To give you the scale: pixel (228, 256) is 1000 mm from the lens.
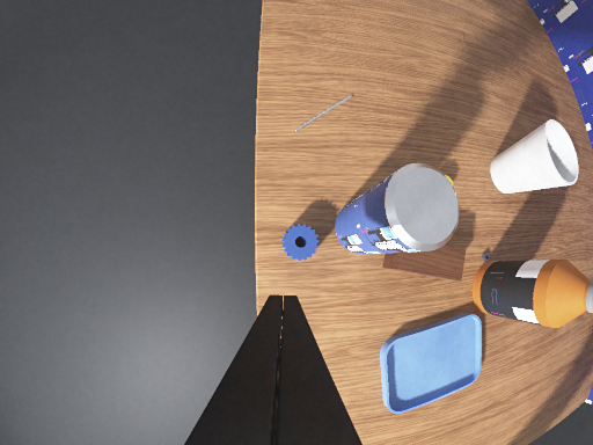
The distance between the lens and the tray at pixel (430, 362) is 306 mm.
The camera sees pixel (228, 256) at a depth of 1000 mm.
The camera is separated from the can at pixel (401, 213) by 167 mm.
